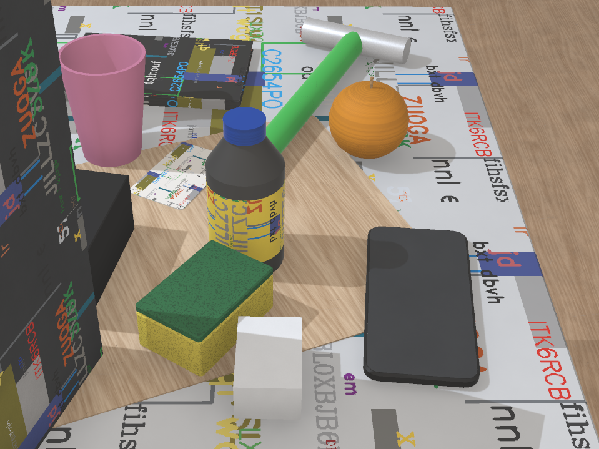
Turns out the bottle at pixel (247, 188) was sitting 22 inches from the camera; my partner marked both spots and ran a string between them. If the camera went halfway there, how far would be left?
11 inches

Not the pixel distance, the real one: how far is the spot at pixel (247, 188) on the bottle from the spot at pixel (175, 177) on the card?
around 5.5 inches

